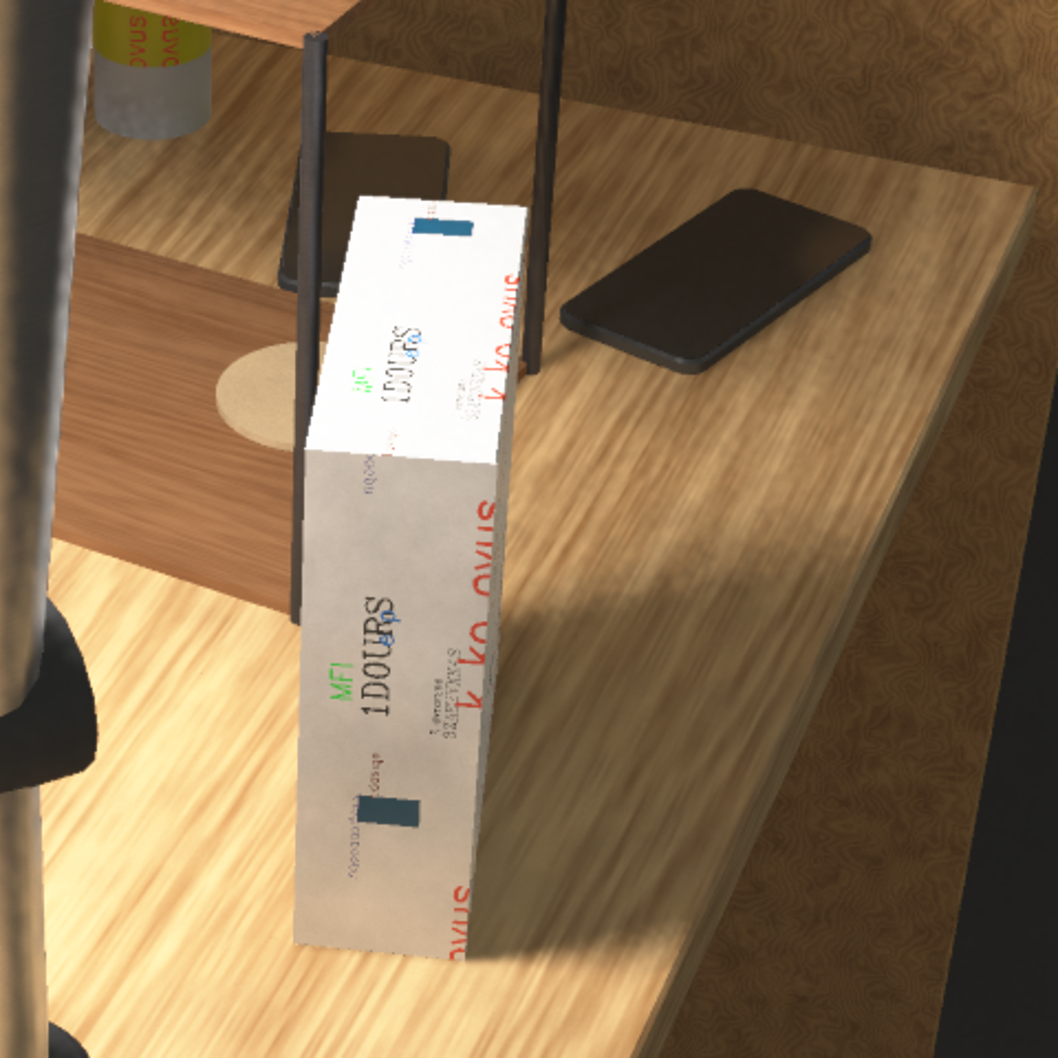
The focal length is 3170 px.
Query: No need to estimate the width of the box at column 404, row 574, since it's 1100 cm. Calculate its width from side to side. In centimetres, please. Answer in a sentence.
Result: 1100 cm can't be right. It looks like about 6.3 cm.
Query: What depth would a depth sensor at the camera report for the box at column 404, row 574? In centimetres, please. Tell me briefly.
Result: Approximately 100.3 cm.
